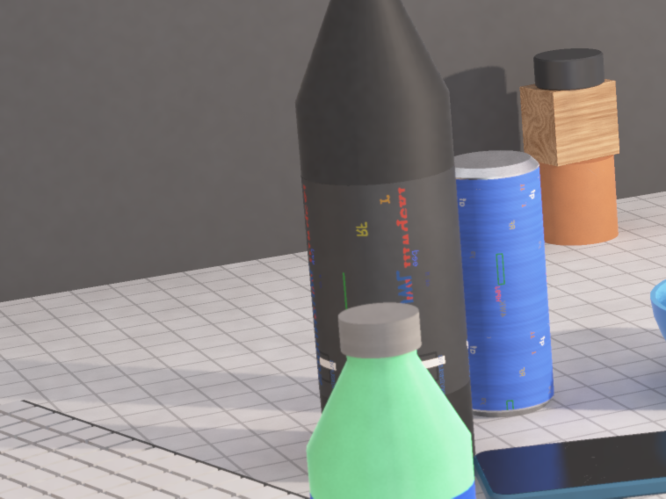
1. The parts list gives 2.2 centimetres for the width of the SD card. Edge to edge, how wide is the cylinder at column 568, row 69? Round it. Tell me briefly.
Roughly 5 centimetres.
